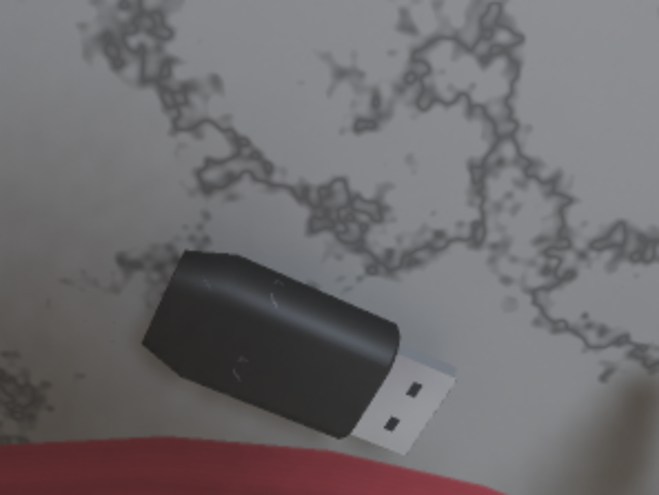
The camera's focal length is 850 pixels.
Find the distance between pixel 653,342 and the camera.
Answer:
Maybe 11.1cm.
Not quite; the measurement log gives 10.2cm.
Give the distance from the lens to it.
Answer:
The stated value is 10.2cm.
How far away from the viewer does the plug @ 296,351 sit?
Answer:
The depth is 9.5cm.
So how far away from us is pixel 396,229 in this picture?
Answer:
9.7cm.
